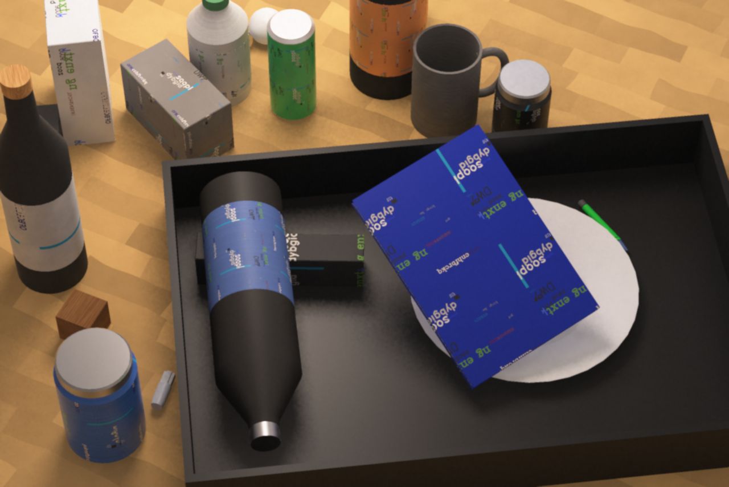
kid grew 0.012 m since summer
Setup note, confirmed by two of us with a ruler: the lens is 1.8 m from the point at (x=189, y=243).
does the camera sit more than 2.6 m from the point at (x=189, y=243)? No
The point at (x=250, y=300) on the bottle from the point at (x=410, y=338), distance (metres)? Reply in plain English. Straight line: 0.16 m.
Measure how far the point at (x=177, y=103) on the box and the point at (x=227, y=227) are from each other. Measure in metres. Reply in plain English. It comes to 0.16 m.
